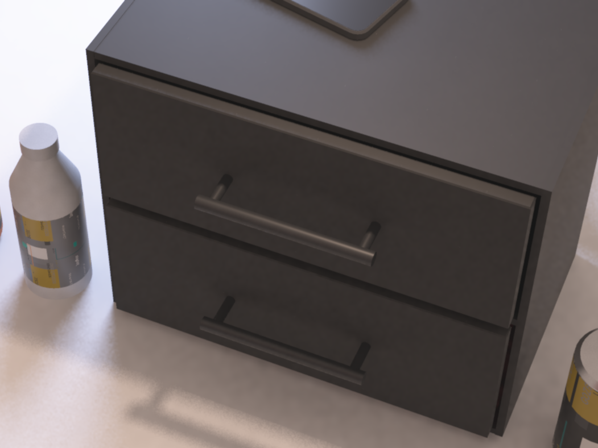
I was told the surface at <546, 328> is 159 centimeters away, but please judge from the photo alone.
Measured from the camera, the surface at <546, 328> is 127.7 centimeters away.
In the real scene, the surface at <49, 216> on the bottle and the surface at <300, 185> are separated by 24.4 centimeters, point to point.
